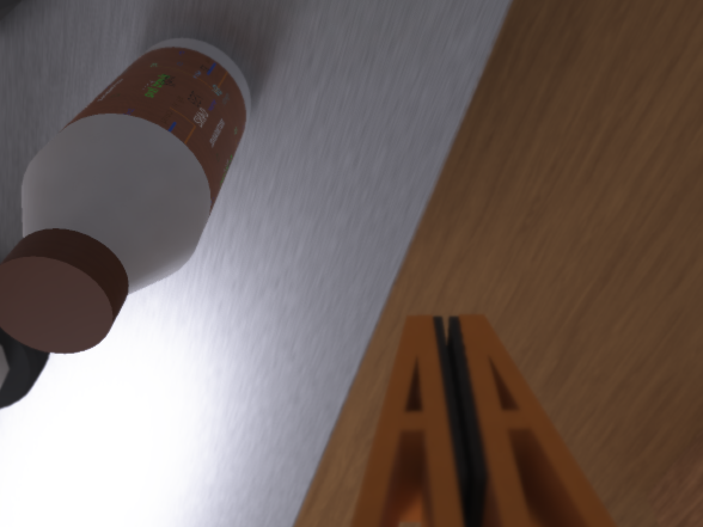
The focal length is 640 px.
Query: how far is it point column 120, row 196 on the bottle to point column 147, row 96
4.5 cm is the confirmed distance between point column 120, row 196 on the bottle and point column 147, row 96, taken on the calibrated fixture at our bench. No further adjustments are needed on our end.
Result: From what you told me, 4.5 cm.
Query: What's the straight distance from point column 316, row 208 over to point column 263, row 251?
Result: It comes to 3.3 cm.
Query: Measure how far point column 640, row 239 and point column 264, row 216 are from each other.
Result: It comes to 83.1 cm.
